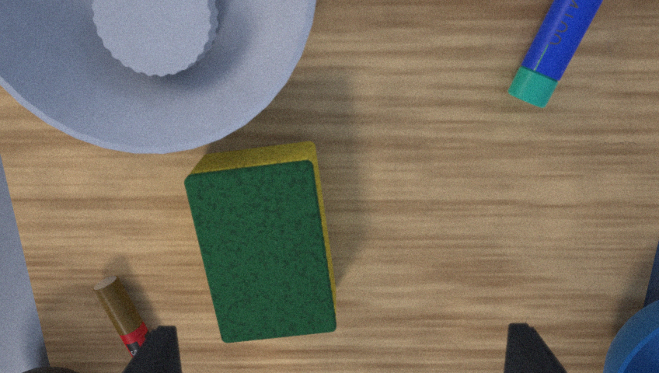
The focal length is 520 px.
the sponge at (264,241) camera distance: 0.243m
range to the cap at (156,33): 0.226m
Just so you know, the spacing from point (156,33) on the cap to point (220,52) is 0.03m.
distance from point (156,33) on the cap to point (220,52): 0.03m
